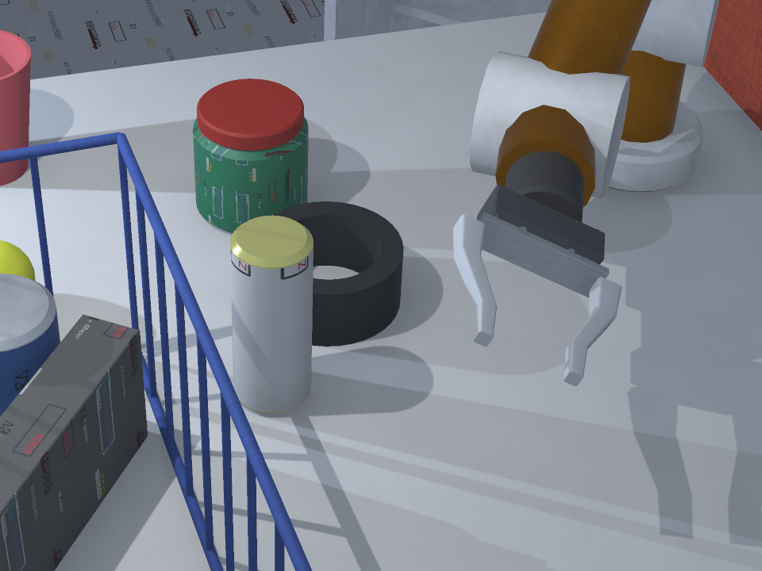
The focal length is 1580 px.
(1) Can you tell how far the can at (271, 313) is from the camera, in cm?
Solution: 100.5 cm, roughly.
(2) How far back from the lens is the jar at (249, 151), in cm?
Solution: It's roughly 116.8 cm from the lens.
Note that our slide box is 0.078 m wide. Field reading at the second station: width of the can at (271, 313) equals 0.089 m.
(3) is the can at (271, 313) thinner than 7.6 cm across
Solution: no
